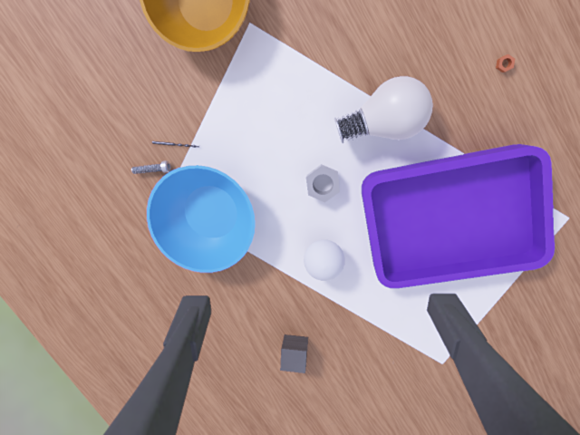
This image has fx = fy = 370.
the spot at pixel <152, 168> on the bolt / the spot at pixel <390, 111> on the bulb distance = 9.7 inches
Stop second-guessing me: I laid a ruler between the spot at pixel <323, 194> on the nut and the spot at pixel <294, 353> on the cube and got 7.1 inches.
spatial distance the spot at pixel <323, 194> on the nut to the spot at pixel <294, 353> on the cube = 7.1 inches
